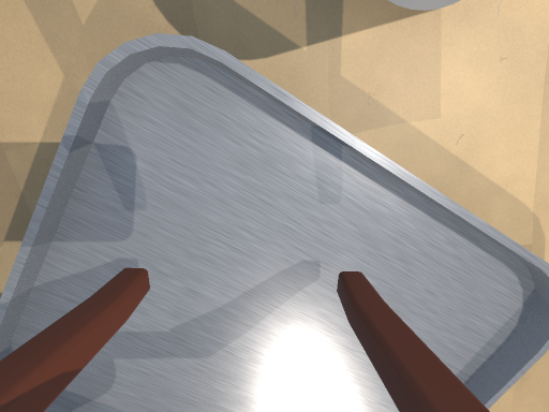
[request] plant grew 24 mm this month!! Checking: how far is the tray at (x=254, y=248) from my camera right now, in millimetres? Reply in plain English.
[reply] Estimated at 124 mm.
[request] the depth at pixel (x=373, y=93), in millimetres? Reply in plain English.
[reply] About 110 mm.
